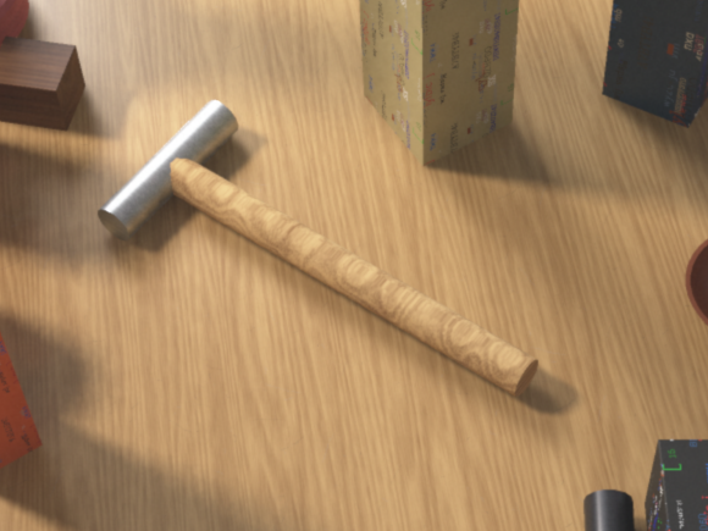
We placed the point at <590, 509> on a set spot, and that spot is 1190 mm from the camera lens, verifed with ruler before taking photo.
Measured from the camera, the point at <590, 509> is 1190 mm away.
